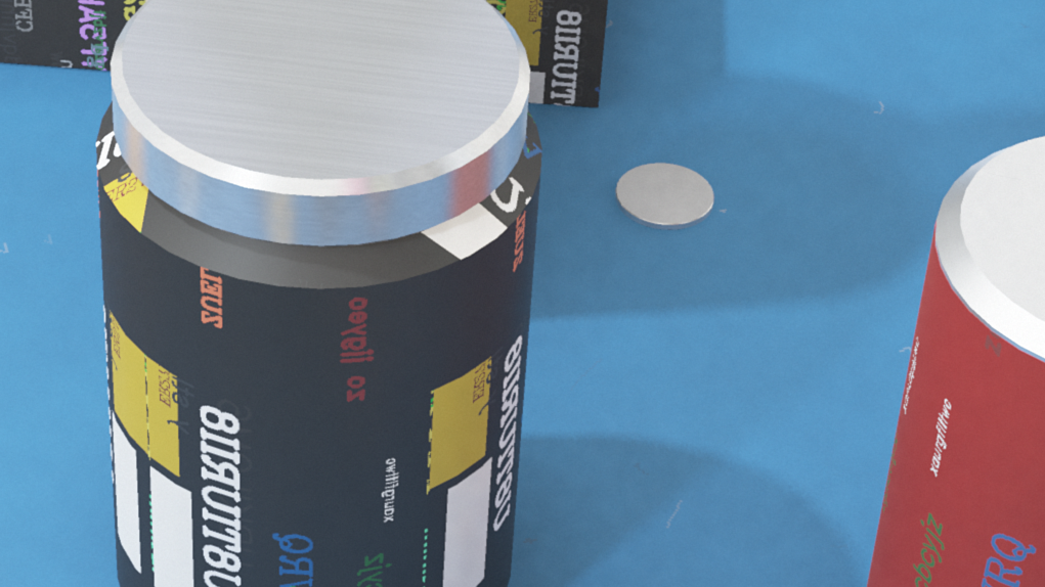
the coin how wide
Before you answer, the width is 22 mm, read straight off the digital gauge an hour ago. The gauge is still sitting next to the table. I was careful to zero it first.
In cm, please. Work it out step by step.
Real size ≈ 2.2 cm (your figure)
There's nothing to calculate: the width is 2.2 cm.
